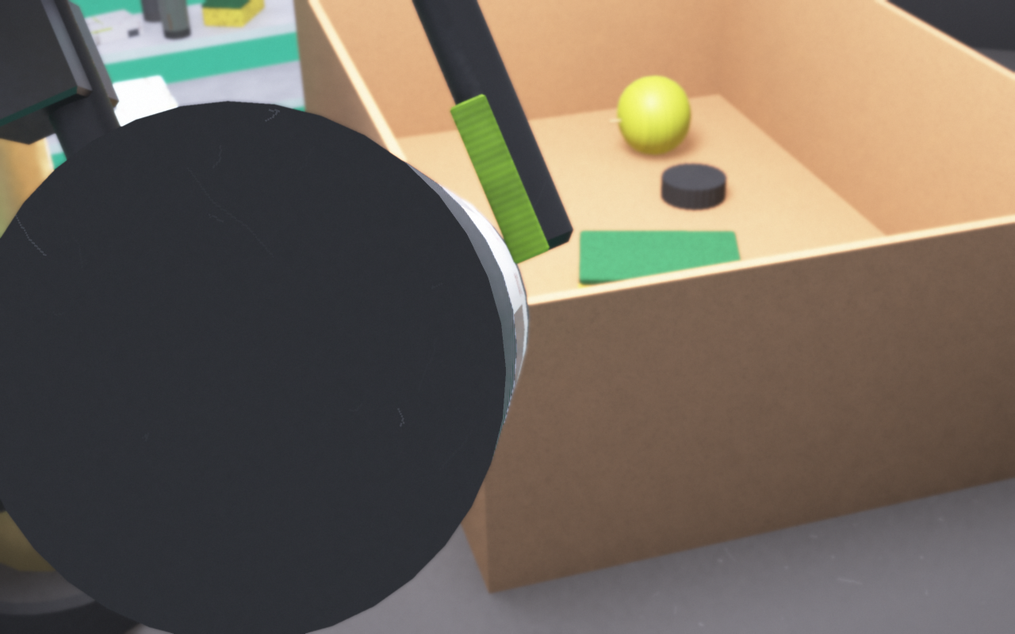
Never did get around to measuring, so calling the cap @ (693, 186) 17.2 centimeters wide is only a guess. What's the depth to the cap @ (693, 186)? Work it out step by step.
Real size ≈ 5.1 cm
Opposite edges: (660, 186), (725, 186)
Apparent size = 725 - 660 = 65 px
Focal length ≈ 1320 px
Distance = focal length · real size / apparent size = 1320 · 5.1 / 65 = 103.6 cm
